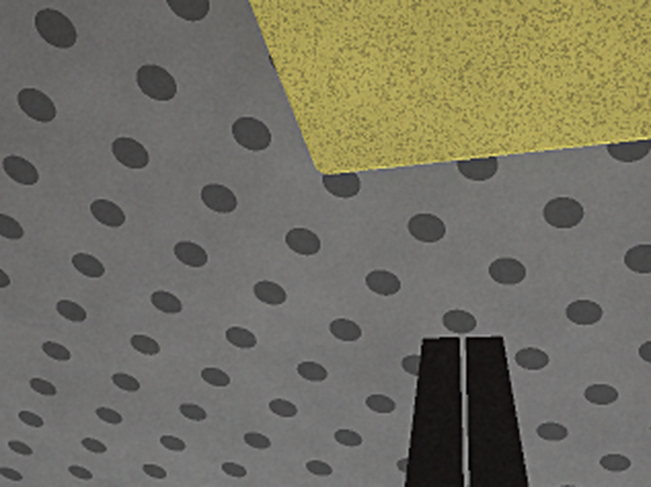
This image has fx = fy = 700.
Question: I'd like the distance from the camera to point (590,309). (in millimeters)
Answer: That's 259mm.

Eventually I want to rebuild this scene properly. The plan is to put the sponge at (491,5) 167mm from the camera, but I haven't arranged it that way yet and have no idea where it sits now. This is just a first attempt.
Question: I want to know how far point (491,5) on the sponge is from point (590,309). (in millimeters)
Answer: Straight line: 141mm.

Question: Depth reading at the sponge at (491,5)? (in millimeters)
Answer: That's 163mm.

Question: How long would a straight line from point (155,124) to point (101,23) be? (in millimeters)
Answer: Looks like 39mm.

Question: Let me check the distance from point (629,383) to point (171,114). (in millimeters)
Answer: About 208mm.

